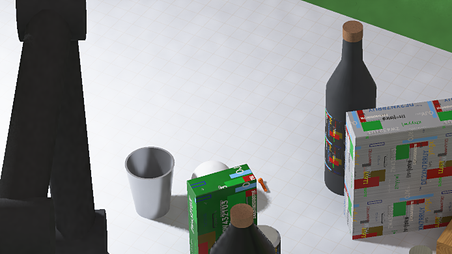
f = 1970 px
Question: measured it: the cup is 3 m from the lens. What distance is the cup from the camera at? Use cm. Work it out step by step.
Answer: Depth = 300.0 cm (as stated)
So the depth is 300.0 cm.
